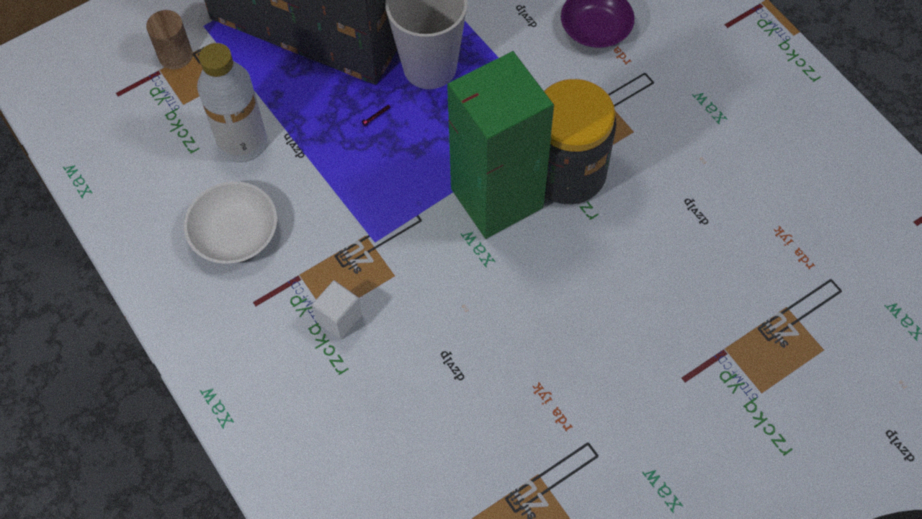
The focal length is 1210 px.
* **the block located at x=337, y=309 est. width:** 4 cm
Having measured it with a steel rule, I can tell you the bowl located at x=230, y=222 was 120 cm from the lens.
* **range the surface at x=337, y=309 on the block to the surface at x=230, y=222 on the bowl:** 17 cm
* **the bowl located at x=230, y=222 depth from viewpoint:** 120 cm
